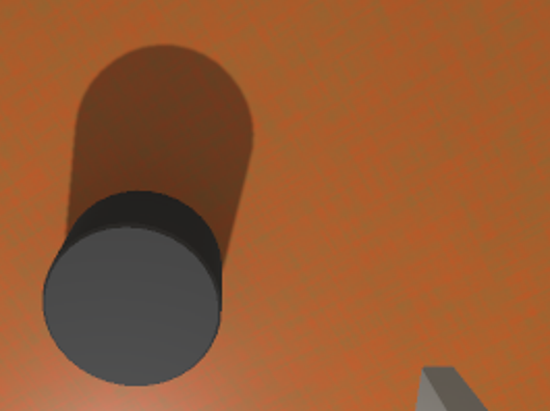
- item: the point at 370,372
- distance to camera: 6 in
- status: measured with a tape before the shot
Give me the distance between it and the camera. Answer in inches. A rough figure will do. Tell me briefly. 6 in from the camera.
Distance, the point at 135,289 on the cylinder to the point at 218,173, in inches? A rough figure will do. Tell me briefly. Straight line: 1 in.
